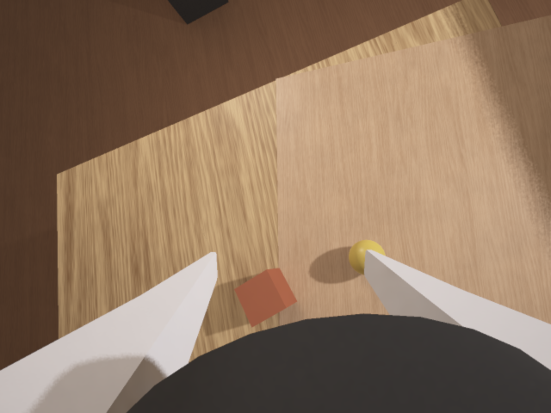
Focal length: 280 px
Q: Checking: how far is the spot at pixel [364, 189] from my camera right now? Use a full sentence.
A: Seen from the camera, the spot at pixel [364, 189] lies at a depth of 370 mm.
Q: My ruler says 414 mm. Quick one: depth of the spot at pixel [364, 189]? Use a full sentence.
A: The camera sees the spot at pixel [364, 189] at a depth of 414 mm.
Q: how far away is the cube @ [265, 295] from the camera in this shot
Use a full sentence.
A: The z-distance from the camera to the cube @ [265, 295] is 378 mm.
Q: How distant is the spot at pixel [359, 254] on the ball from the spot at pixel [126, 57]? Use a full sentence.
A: Taking depth into account, the spot at pixel [359, 254] on the ball and the spot at pixel [126, 57] are 2627 mm apart.
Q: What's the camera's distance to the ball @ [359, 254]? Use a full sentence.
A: The depth at the ball @ [359, 254] is 358 mm.
